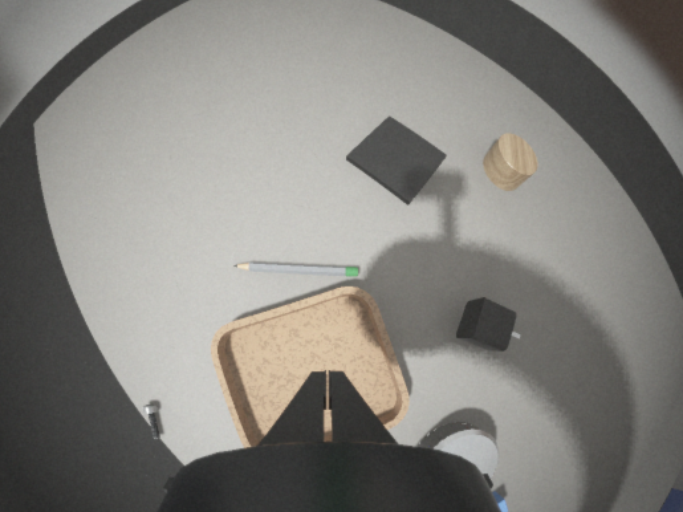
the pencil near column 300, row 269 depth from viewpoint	25 cm
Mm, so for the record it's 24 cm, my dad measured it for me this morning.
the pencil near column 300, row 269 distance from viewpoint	24 cm
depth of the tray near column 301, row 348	23 cm
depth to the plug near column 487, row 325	21 cm
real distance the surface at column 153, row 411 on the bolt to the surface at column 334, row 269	22 cm
